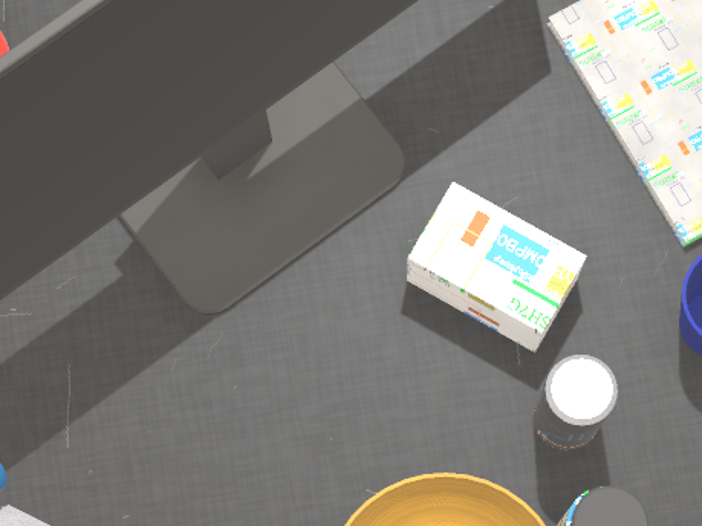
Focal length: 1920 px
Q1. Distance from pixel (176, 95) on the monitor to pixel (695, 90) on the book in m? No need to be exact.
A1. approx 0.5 m

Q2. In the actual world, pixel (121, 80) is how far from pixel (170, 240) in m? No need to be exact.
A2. Around 0.4 m.

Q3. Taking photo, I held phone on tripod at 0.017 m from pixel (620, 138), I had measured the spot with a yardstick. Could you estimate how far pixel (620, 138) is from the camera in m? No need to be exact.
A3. I think there's been a mix-up: it looks like 1.6 m, not 0.017 m.

